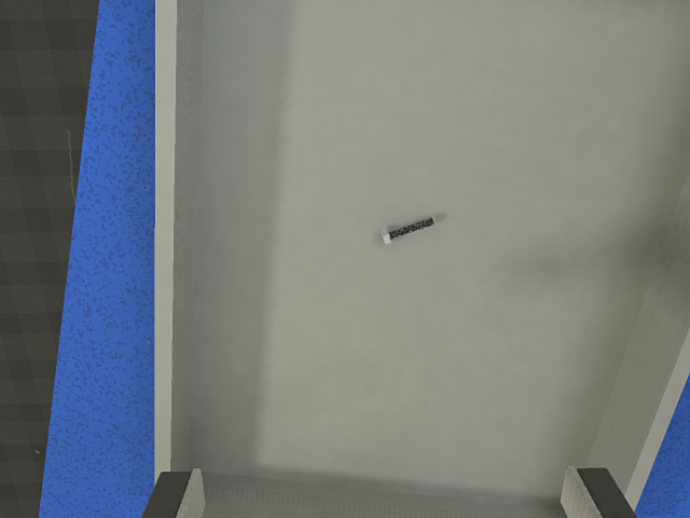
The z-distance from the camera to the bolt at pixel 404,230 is 23cm.
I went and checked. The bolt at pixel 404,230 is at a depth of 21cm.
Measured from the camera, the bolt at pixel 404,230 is 21cm away.
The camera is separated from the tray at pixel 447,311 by 23cm.
